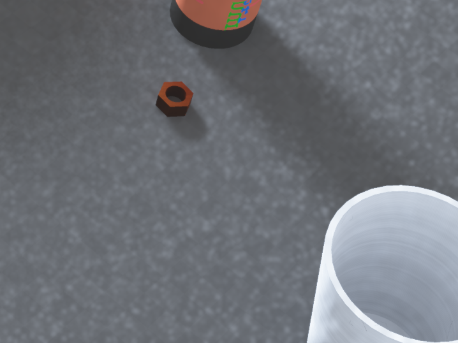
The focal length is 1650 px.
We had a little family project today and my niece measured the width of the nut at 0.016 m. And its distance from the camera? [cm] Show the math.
Physical size = 1.6 cm (from the question)
Edge pixels: (159, 92), (189, 105)
Apparent size = √((189 − 159)² + (105 − 92)²) = 33 px
Depth = focal length × physical size ÷ apparent size = 1650 × 1.6 ÷ 33 = 80.0 cm
